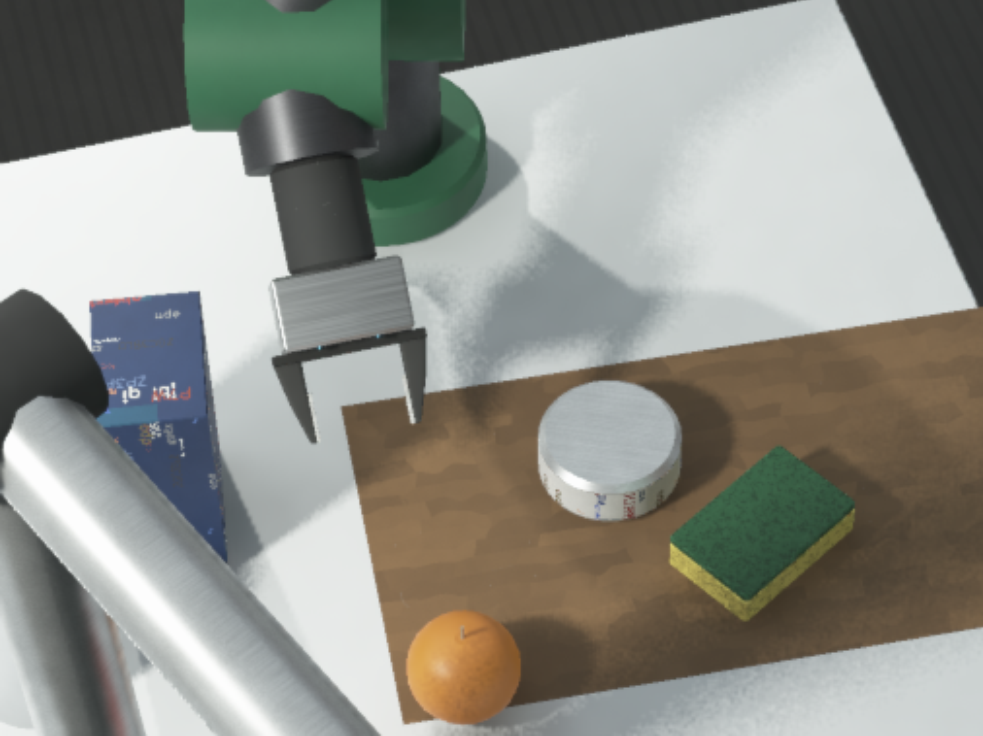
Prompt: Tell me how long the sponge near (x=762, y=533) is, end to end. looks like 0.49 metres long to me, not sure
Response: 0.1 metres or so.

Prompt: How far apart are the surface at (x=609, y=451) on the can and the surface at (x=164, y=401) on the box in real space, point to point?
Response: Roughly 0.28 metres.

